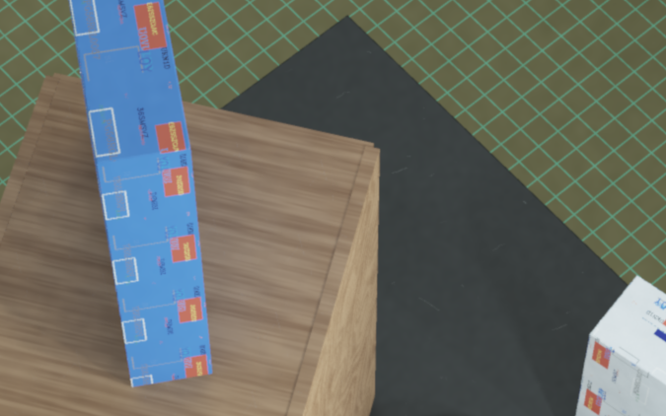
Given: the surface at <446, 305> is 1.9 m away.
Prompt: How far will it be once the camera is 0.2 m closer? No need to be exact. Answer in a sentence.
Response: Going by the figure you gave, it's 1.7 m.

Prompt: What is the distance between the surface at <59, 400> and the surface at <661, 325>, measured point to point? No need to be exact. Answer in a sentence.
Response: The direct distance between the surface at <59, 400> and the surface at <661, 325> works out to 0.4 m.

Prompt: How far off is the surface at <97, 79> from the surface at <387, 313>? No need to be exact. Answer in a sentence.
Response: The direct distance between the surface at <387, 313> and the surface at <97, 79> works out to 0.6 m.

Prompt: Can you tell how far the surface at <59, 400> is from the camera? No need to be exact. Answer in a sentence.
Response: Seen from the camera, the surface at <59, 400> lies at a depth of 1.5 m.

